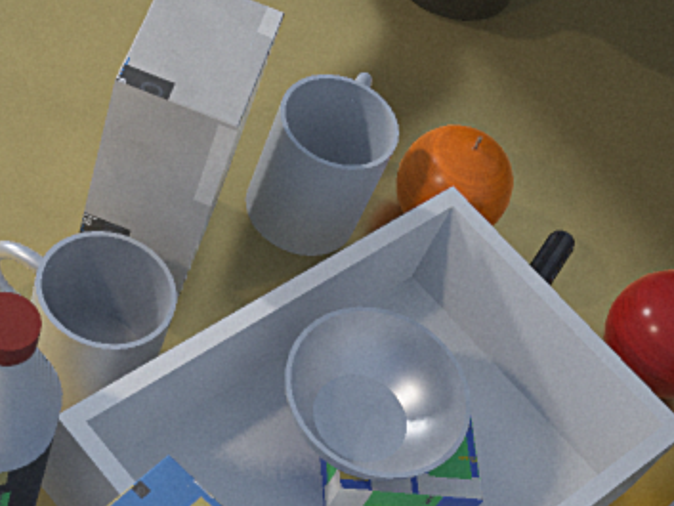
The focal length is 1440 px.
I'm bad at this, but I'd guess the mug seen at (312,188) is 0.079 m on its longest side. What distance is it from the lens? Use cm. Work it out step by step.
Real span ≈ 11.8 cm
Endpoints: (278, 244), (364, 73)
Apparent span = √((364 - 278)² + (244 - 73)²) = 191 px
Depth = focal length · real span / apparent span = 1440 · 11.8 / 191 = 89.0 cm
